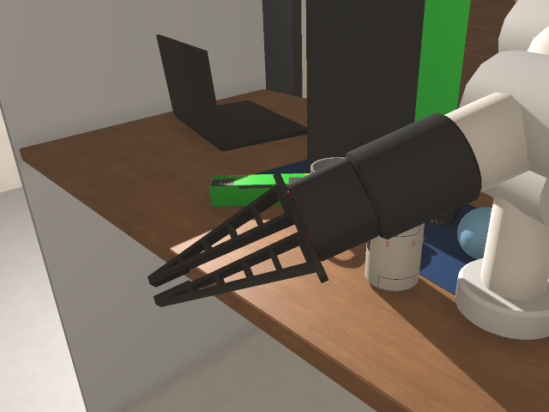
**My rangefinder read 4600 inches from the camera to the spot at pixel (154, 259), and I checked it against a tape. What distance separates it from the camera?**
4600 inches can't be right. It looks like about 56.8 inches.

